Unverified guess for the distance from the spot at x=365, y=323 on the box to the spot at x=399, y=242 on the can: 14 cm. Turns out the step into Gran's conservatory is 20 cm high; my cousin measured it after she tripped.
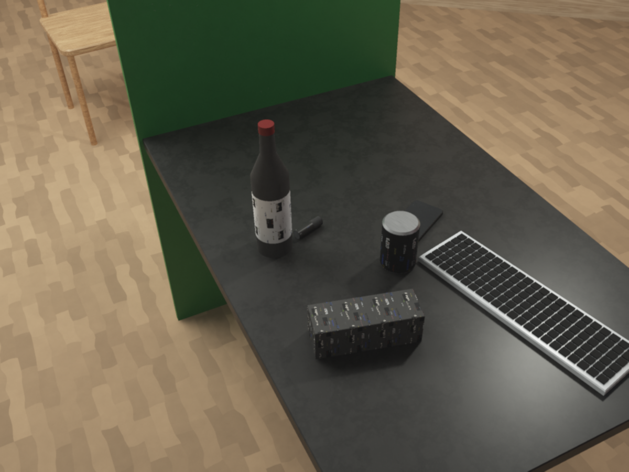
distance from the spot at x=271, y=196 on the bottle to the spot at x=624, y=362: 70.1 cm.
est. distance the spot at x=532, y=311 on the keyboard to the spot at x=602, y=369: 16.1 cm.
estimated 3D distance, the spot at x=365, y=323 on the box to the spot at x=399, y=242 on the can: 20.6 cm.
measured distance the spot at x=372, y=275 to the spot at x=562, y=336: 37.6 cm.
